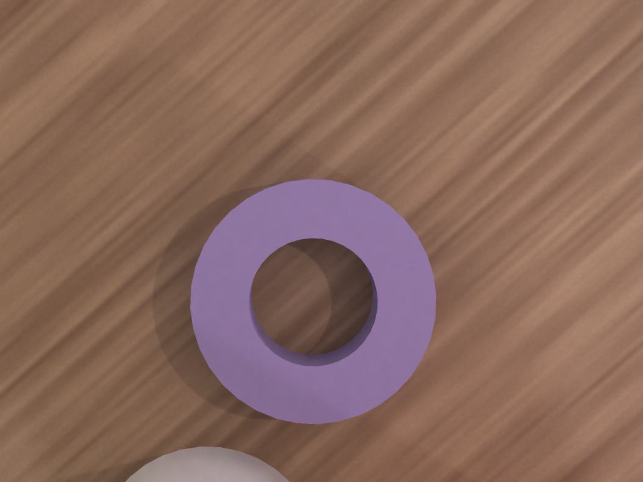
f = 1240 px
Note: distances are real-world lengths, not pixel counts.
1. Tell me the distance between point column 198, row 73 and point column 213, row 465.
0.101 meters
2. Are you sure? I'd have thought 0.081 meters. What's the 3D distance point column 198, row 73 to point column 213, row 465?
0.101 meters
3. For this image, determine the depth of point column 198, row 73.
0.324 meters
